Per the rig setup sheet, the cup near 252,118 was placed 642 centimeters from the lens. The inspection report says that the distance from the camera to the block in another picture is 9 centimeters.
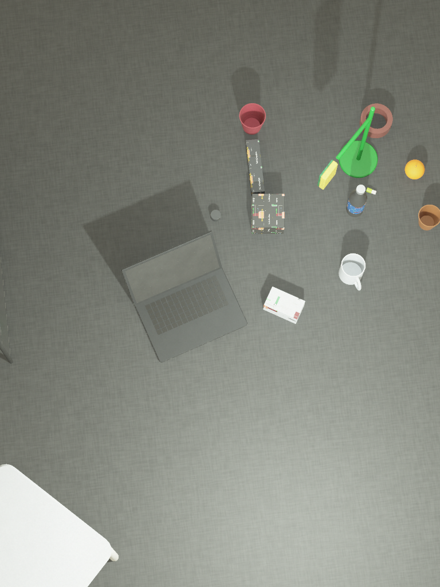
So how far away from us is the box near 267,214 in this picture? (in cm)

around 622 centimeters

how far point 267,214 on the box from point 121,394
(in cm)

around 94 centimeters

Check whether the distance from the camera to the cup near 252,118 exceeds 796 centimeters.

nope

